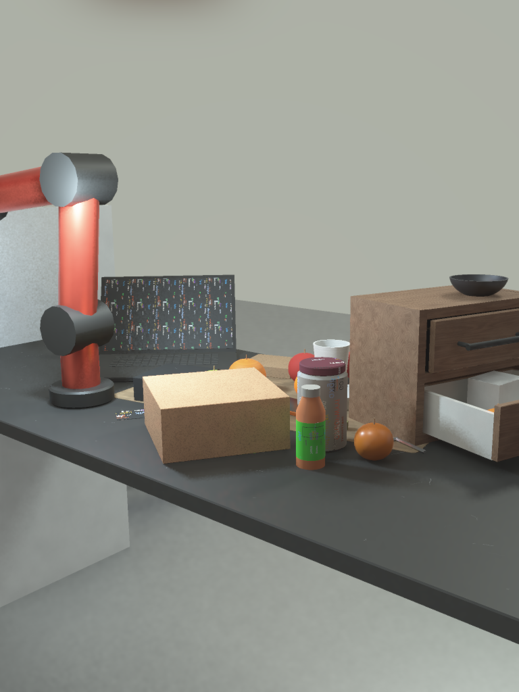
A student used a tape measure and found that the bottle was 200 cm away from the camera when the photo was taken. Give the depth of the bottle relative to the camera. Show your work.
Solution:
Depth ≈ 200.0 cm (as stated)
Answer: 200.0 cm
